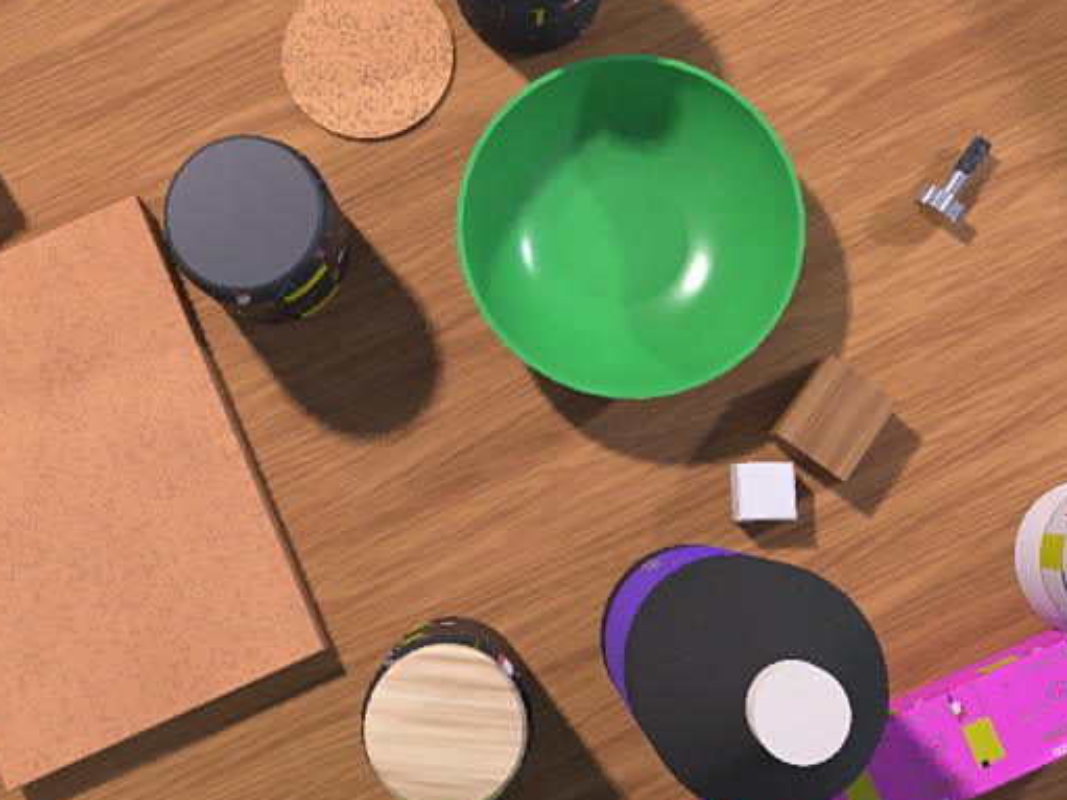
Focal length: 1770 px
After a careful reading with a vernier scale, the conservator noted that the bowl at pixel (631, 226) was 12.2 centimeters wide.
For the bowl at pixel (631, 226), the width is 12.2 centimeters.
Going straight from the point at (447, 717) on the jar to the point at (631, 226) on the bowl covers 20.6 centimeters.
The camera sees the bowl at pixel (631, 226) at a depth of 66.3 centimeters.
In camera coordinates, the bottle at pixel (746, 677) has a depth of 43 centimeters.
